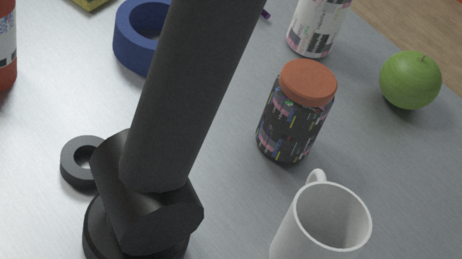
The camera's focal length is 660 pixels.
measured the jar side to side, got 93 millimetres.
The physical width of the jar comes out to 93 millimetres.
